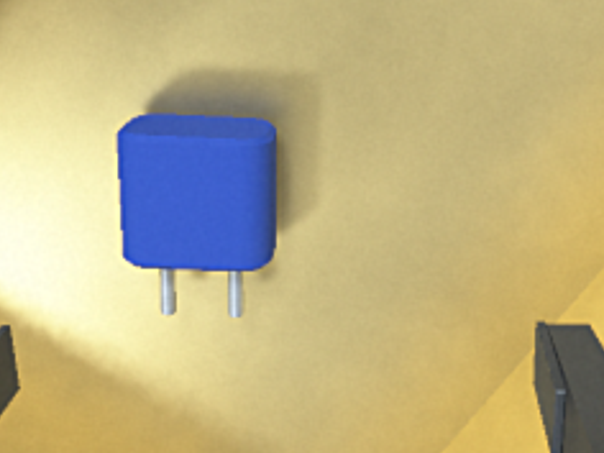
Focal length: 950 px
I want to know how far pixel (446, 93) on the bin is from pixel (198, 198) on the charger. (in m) Approx. 0.07 m
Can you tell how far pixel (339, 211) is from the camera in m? Approx. 0.28 m
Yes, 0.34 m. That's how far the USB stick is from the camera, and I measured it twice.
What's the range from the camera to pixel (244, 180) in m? Approx. 0.25 m
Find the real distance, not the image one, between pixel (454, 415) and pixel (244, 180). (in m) Approx. 0.11 m
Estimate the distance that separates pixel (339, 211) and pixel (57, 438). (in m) Approx. 0.12 m
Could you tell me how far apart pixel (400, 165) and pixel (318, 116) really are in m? Approx. 0.03 m
